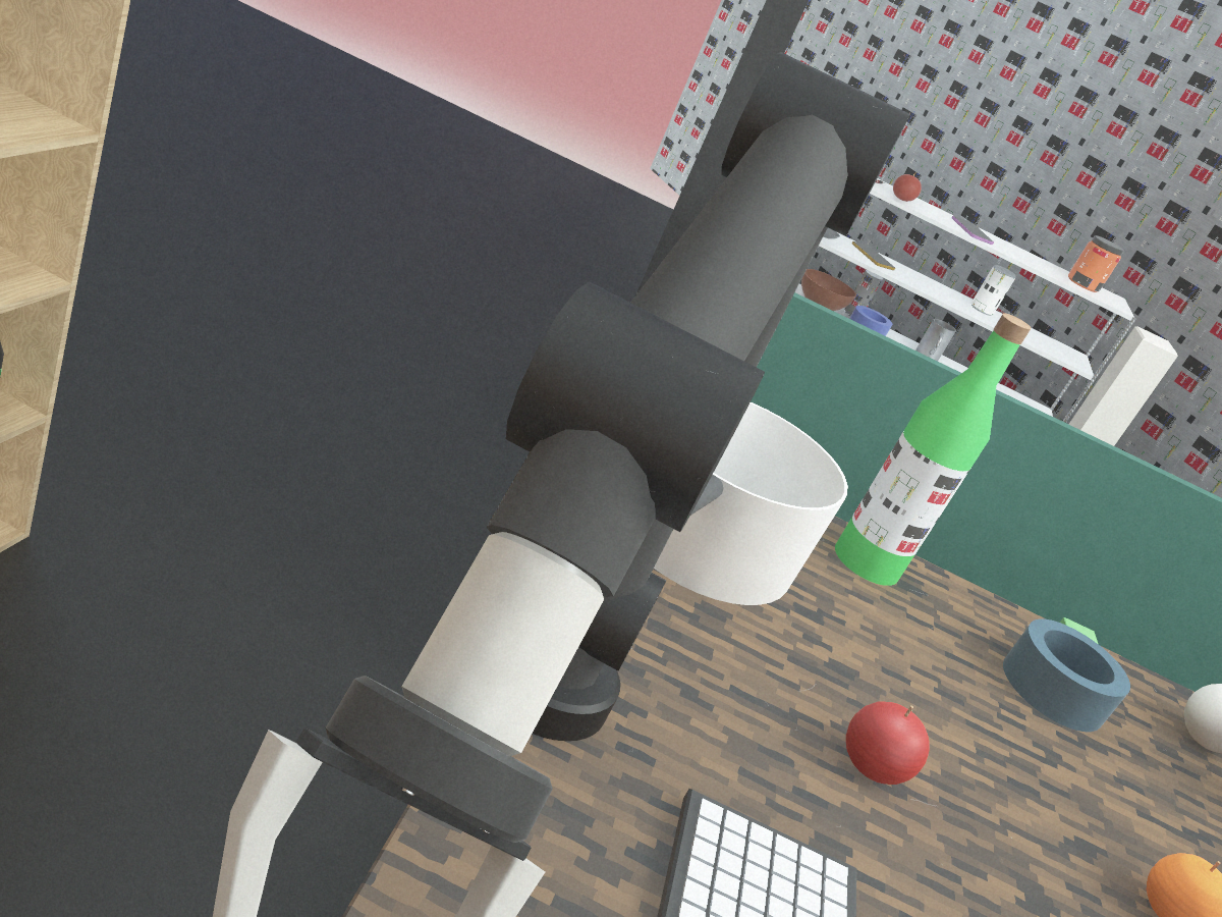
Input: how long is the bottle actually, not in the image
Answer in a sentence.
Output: I'd say 31 cm.
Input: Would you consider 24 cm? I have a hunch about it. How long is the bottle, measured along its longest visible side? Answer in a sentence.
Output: My estimate is 31 cm.
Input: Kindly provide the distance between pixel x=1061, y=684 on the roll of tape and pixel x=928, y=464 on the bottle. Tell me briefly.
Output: Estimated: 24 cm.
